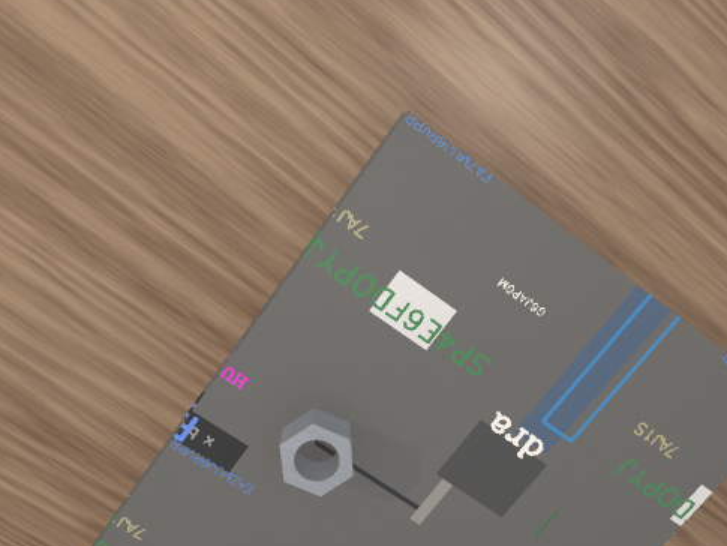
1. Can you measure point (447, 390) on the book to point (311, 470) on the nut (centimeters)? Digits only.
3.7
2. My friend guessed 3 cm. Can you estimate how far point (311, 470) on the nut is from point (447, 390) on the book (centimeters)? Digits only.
3.7
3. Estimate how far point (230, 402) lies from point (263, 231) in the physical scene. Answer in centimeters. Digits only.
4.1
